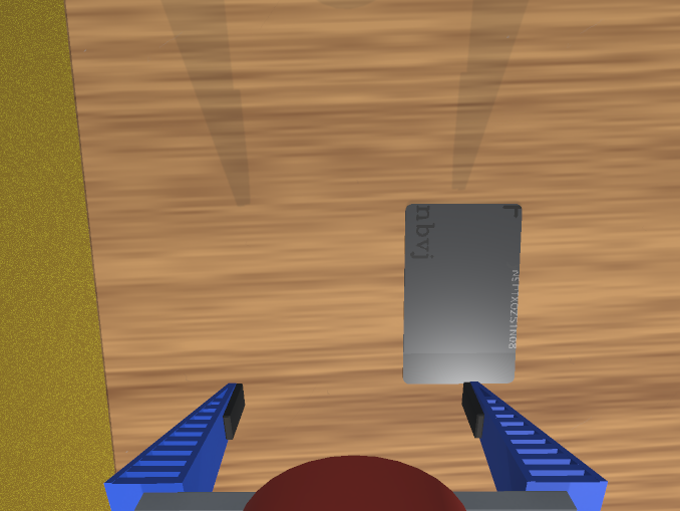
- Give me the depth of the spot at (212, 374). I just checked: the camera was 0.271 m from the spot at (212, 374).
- 0.271 m
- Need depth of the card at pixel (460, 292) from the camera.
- 0.265 m
